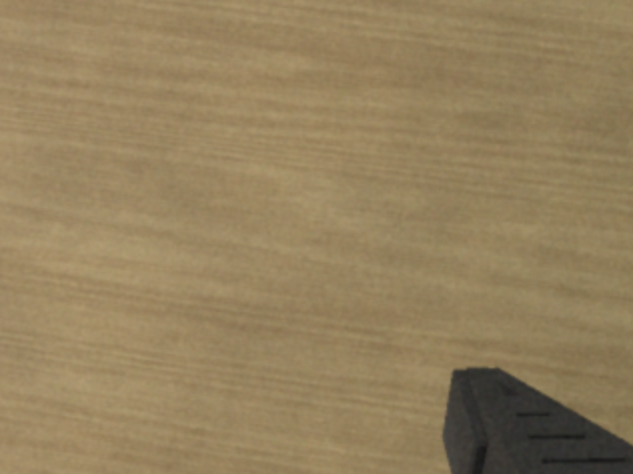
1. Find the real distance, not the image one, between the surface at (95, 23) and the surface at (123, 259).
9.5 cm
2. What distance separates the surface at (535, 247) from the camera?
38.5 cm
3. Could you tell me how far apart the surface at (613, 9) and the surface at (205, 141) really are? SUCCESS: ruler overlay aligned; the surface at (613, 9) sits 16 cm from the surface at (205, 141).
16 cm
